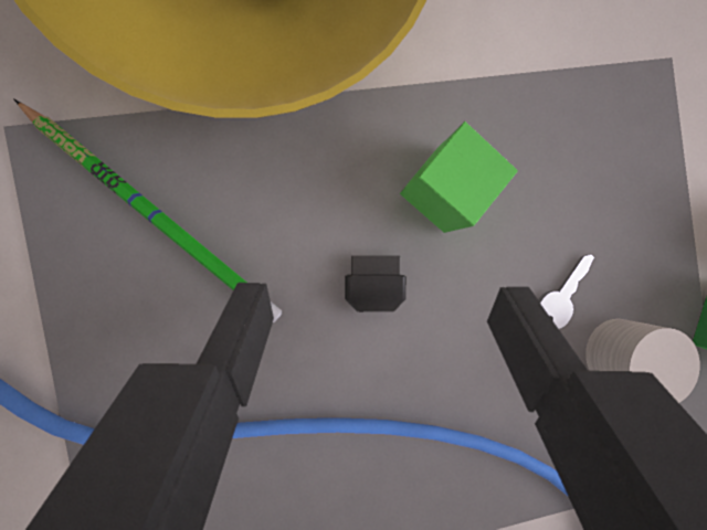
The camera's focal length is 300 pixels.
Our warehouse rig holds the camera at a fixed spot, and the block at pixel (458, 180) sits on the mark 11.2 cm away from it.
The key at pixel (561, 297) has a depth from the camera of 14.4 cm.
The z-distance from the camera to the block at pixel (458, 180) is 11.2 cm.
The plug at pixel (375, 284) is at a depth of 13 cm.
